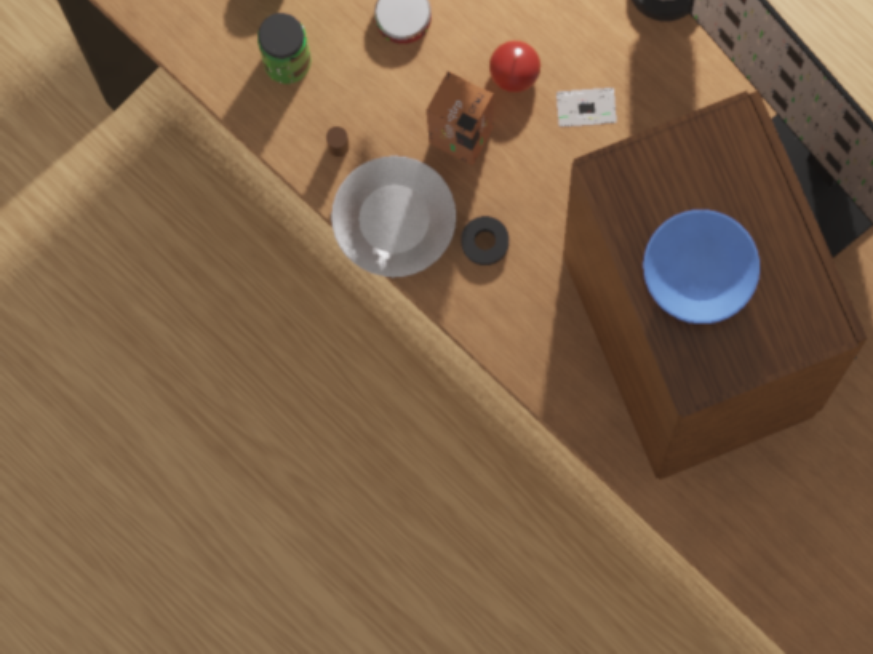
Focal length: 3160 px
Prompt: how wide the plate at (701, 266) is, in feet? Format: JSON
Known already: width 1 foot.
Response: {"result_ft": 1}

